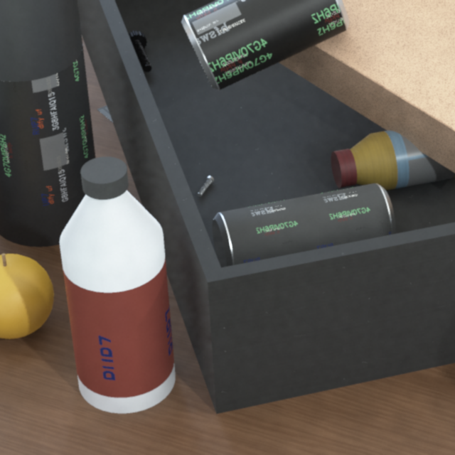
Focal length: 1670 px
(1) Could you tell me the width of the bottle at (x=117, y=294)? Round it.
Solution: around 7 cm
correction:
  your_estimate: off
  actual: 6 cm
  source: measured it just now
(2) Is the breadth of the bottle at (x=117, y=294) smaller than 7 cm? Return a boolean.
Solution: true
